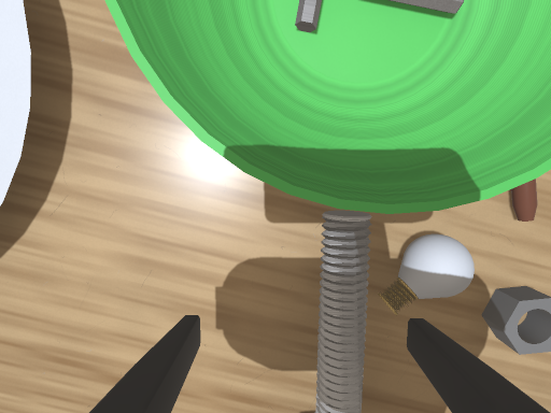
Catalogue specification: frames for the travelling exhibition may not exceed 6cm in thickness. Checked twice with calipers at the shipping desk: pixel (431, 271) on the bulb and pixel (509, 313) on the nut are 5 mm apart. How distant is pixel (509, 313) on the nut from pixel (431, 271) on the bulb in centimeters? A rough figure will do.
Roughly 5cm. The 5 mm figure must have the wrong number or unit.
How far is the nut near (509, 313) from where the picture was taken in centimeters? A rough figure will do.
Somewhere near 13cm.
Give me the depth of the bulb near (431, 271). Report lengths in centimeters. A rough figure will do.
The camera is 11cm from the bulb near (431, 271).
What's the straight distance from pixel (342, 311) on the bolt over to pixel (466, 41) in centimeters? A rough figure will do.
approx 12cm
